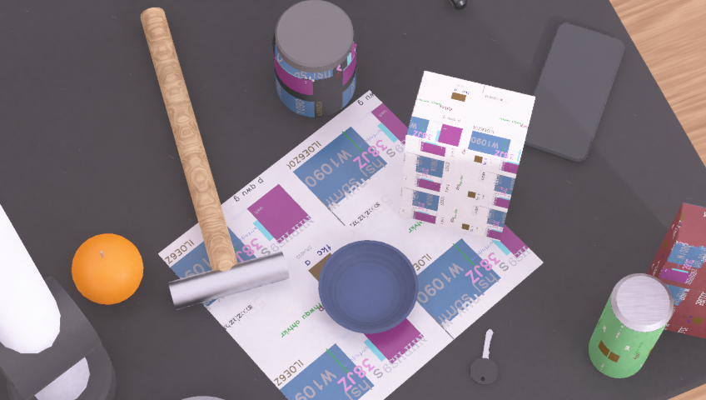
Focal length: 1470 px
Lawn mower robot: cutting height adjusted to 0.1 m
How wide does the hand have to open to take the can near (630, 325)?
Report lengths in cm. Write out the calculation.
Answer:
Depth ≈ 126.0 cm
Edge pixels: (603, 312), (657, 339)
Apparent size = sqrt((657 - 603)^2 + (339 - 312)^2) = 60 px
Actual size = depth * apparent size / focal length = 126.0 * 60 / 1470 = 5.1 cm
